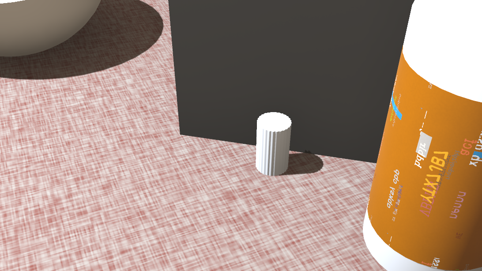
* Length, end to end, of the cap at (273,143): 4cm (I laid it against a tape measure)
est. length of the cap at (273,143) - 4cm
